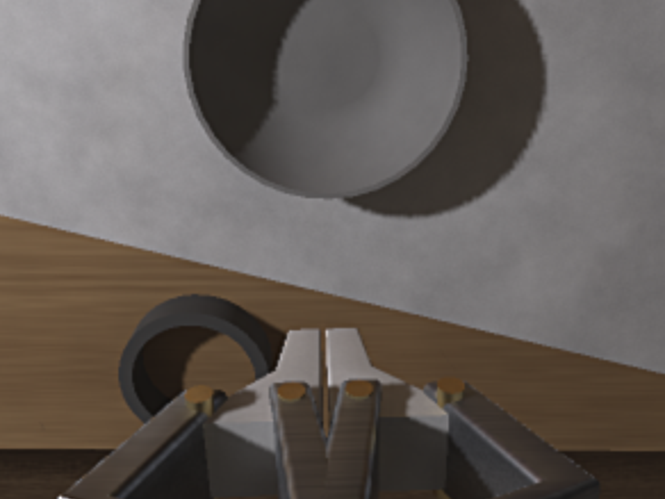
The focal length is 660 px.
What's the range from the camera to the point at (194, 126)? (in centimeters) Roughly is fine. 37 cm.
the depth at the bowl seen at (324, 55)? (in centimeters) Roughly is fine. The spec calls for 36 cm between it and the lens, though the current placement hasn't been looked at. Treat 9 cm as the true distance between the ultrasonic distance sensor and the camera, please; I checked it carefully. 35 cm.
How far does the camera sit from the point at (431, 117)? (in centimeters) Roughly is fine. 34 cm.
